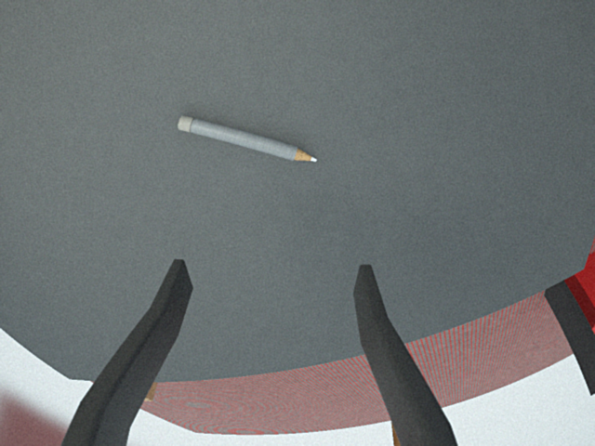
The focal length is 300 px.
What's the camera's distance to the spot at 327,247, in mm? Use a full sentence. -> The z-distance from the camera to the spot at 327,247 is 266 mm.
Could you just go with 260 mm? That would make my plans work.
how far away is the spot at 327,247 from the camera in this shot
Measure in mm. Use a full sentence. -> The camera is separated from the spot at 327,247 by 266 mm.
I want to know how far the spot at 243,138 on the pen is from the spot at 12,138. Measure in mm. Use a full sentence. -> Measured point to point, the spot at 243,138 on the pen and the spot at 12,138 are 251 mm apart.
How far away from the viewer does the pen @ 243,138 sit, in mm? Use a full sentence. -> The pen @ 243,138 has a depth from the camera of 193 mm.
